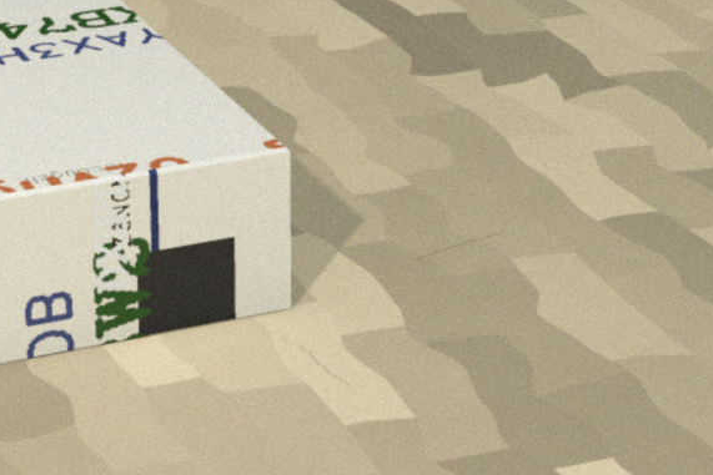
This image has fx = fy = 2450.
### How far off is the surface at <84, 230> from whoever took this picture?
Looks like 0.49 m.

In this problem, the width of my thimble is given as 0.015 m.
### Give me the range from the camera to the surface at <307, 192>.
That's 0.576 m.

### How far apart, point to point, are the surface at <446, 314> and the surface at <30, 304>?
Somewhere around 0.089 m.

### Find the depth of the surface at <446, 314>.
About 0.518 m.

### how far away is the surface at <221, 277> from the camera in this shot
Somewhere near 0.508 m.

